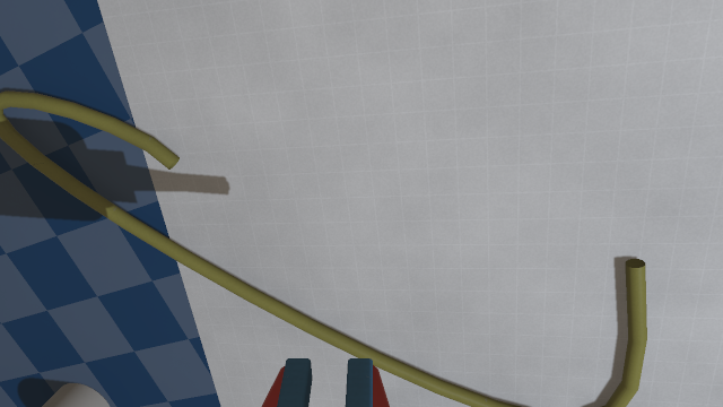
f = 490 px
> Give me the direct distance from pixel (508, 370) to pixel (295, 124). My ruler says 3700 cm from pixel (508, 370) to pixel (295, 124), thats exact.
Roughly 13.5 cm. The 3700 cm figure must have the wrong number or unit.
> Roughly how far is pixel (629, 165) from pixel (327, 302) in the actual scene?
roughly 12.7 cm
